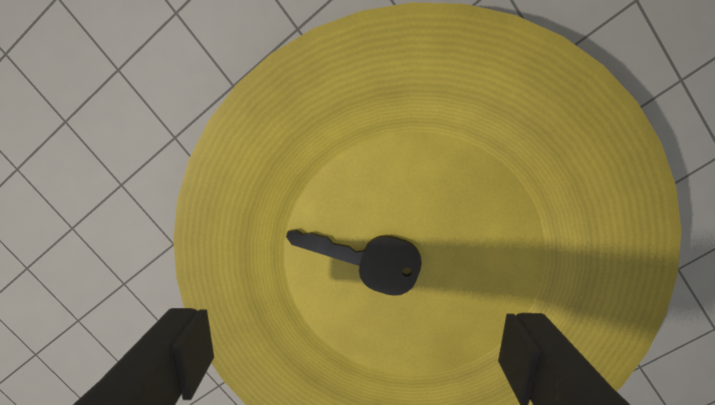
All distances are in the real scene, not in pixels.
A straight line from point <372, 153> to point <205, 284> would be 0.086 m long.
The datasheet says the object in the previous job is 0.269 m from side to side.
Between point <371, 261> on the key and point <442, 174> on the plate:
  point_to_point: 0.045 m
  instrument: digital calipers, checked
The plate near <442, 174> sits 0.133 m from the camera.
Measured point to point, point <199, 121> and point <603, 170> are 0.154 m apart.
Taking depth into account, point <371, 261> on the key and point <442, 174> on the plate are 0.045 m apart.
